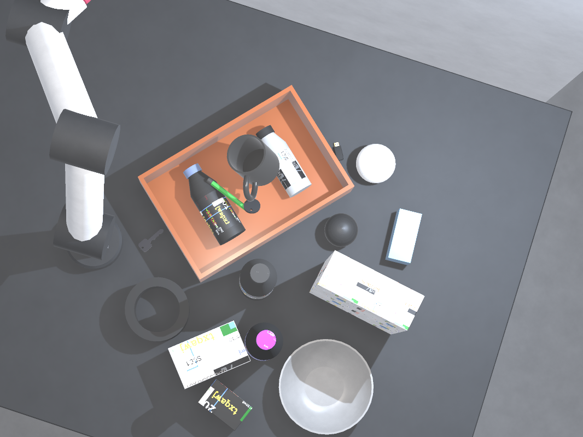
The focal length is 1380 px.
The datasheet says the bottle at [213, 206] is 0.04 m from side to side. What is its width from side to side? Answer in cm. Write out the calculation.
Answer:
Real span = 4.0 cm (given)
Answer: 4.0 cm
